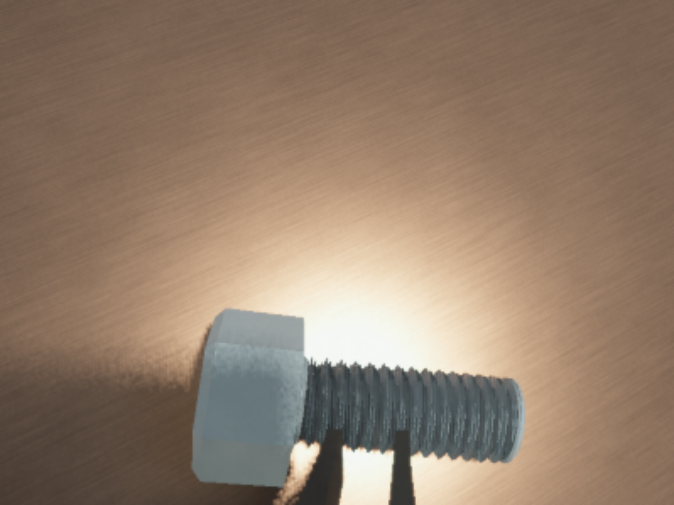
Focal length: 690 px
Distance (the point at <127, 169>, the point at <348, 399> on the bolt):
7.8 cm.
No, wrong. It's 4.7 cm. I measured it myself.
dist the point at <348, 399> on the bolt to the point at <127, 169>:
4.7 cm.
